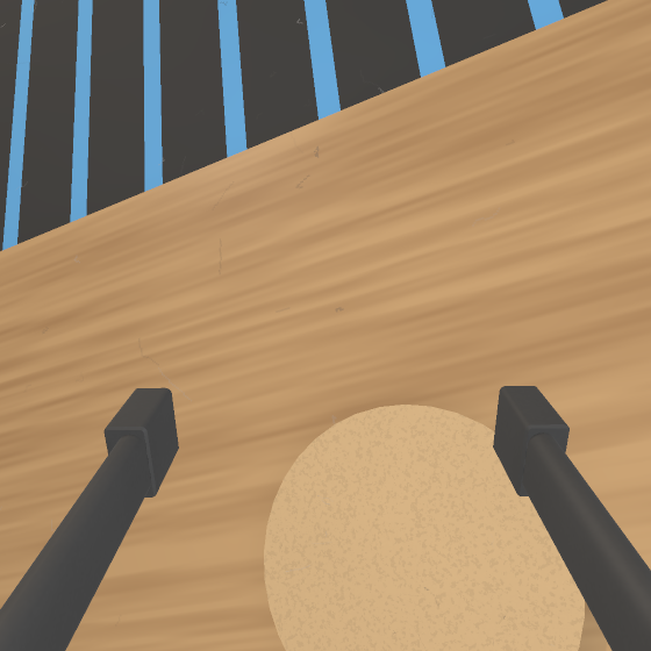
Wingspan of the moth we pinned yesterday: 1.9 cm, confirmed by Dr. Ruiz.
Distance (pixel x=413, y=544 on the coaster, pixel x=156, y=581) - 9.2 cm
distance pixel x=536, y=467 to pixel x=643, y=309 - 7.6 cm
